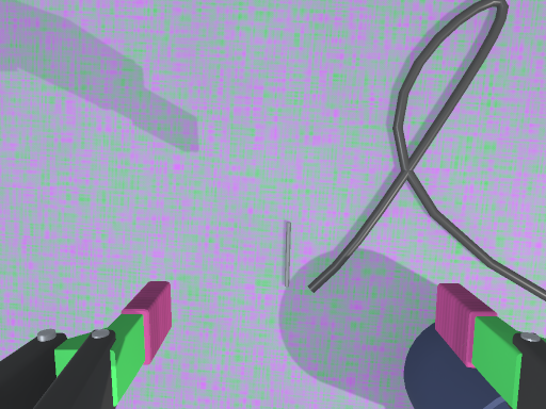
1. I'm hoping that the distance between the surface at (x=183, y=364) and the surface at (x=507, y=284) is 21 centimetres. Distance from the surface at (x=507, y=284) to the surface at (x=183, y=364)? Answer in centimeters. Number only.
23.8
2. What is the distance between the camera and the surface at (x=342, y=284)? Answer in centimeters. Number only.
29.8
